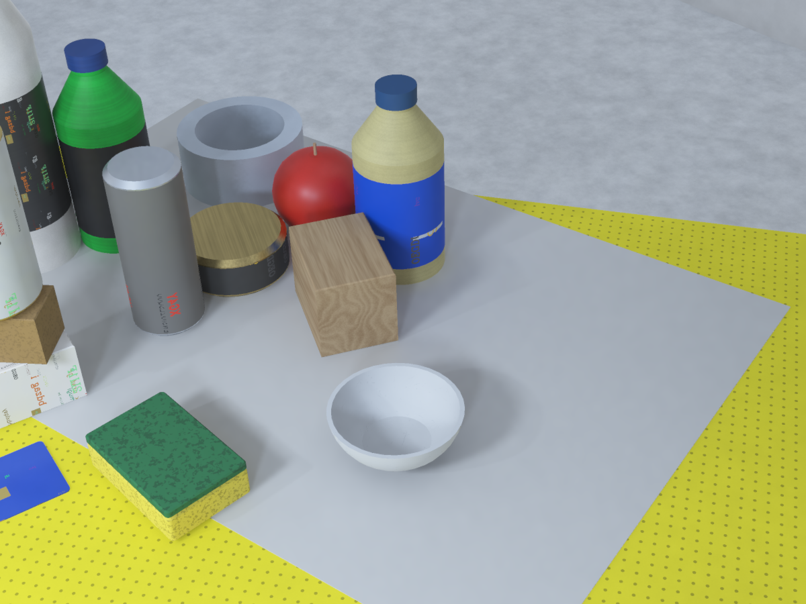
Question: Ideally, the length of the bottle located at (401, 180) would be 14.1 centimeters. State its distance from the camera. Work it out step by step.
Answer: Actual span ≈ 16.1 cm
Opposite edges: (395, 74), (402, 284)
Span in pixels = √((402 - 395)² + (284 - 74)²) = 210 px
Focal length ≈ 1210 px
Distance = focal length × actual span / span in pixels = 1210 × 16.1 / 210 = 92.8 cm
